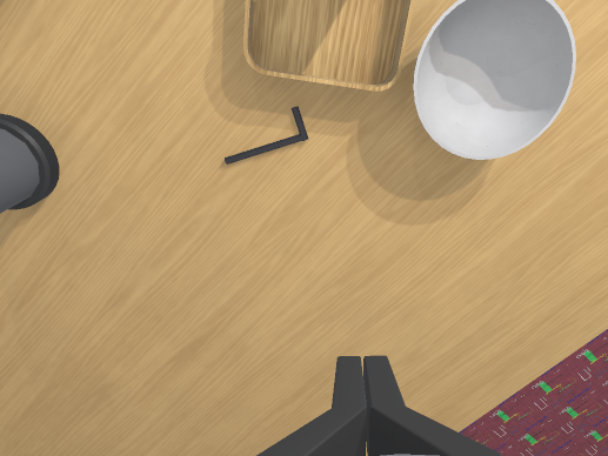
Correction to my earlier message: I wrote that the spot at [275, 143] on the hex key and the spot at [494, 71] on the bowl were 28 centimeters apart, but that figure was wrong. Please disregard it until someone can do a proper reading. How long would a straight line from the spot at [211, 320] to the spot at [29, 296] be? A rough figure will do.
Close to 20 centimeters.
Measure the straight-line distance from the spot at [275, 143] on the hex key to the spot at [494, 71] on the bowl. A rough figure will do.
About 22 centimeters apart.
